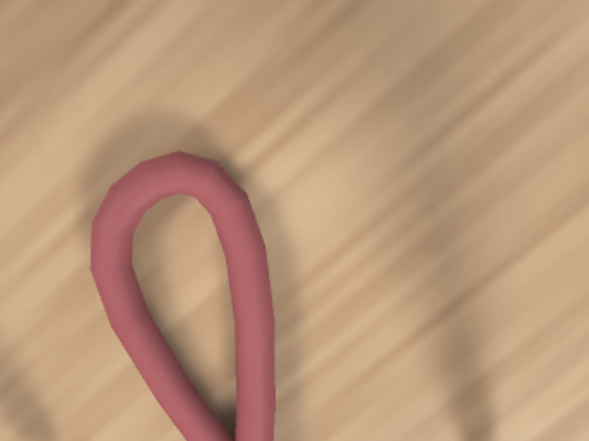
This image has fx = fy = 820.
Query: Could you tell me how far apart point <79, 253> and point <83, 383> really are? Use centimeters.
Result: 2.2 centimeters
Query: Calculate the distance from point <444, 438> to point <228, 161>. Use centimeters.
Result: 5.8 centimeters
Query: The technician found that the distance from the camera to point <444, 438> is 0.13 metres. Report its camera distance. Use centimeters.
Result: 13 centimeters
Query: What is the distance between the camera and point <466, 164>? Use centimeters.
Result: 12.1 centimeters
